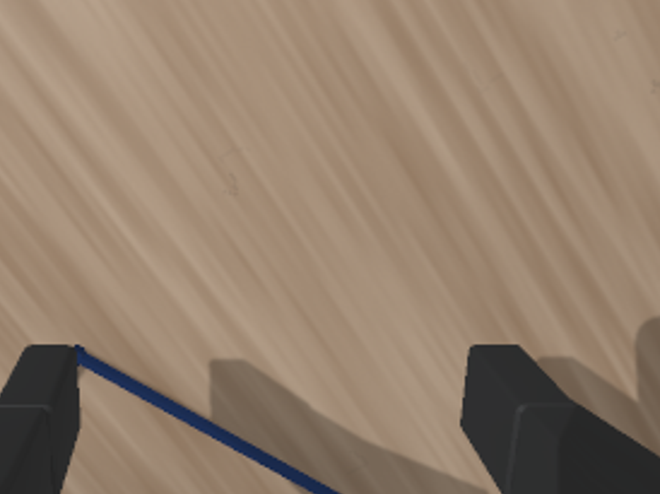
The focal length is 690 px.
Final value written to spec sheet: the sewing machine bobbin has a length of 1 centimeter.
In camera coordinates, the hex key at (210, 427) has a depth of 14.9 centimeters.
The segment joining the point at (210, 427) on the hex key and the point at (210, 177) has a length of 5.5 centimeters.
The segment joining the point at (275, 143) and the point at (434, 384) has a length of 6.2 centimeters.
